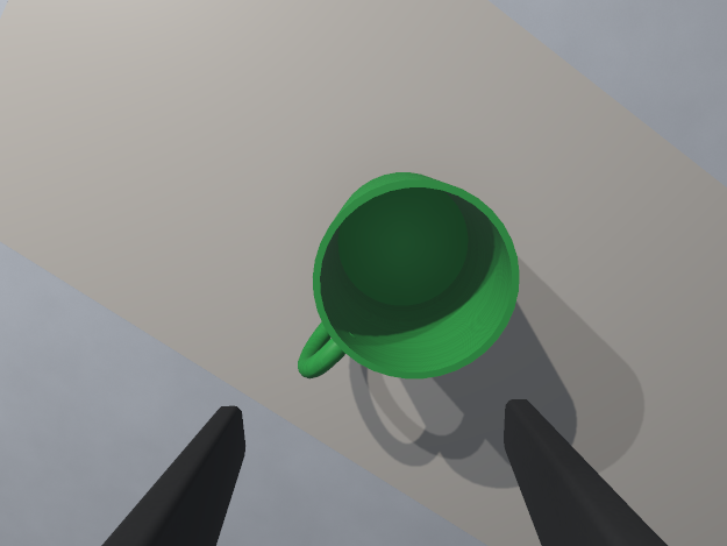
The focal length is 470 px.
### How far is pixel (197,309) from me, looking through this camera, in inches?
approximately 11.7 inches

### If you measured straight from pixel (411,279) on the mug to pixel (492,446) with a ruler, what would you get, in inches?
approximately 5.1 inches

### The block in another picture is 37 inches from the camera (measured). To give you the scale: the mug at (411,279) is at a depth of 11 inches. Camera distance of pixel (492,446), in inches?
approximately 12.2 inches

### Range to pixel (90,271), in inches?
approximately 11.3 inches

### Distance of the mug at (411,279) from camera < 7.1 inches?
no

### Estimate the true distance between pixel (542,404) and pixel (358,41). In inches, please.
approximately 9.6 inches

